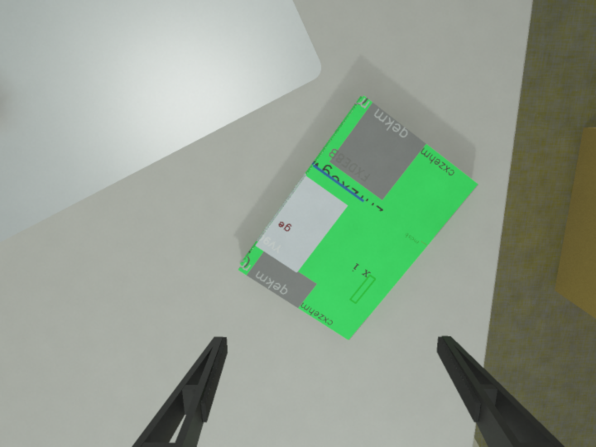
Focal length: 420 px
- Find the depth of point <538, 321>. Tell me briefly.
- Roughly 145.7 centimetres from the viewpoint.
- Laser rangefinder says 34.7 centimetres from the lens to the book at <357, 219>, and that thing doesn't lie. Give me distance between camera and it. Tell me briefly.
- 34.7 centimetres, going by the figure you gave.
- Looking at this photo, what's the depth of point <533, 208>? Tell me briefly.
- Depth: 137.6 centimetres.
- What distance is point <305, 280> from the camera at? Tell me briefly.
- Depth: 36 centimetres.
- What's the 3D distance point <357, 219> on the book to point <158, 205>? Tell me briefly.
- Straight line: 16.7 centimetres.
